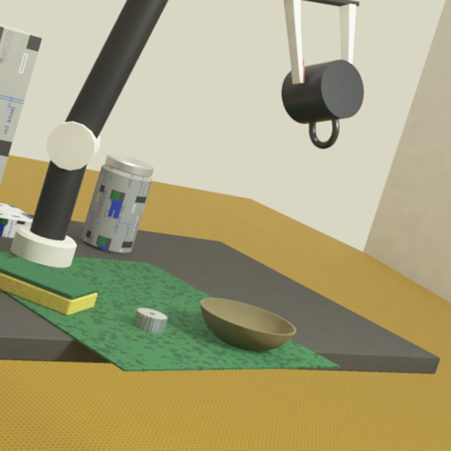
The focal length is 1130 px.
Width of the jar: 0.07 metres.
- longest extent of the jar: 0.13 metres
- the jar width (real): 0.07 metres
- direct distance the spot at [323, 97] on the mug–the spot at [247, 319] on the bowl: 0.28 metres
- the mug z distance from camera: 1.32 metres
